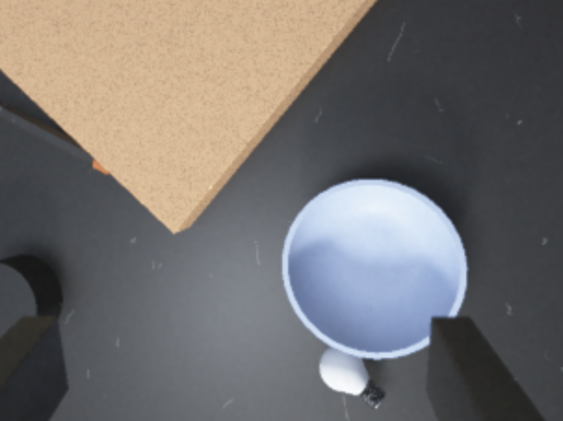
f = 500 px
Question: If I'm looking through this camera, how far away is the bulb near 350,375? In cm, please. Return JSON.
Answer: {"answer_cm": 27.6}

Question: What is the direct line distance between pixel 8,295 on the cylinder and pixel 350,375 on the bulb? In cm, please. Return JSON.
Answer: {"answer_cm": 21.4}

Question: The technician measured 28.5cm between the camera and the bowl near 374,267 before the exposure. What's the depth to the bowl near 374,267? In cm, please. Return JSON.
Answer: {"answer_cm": 28.5}

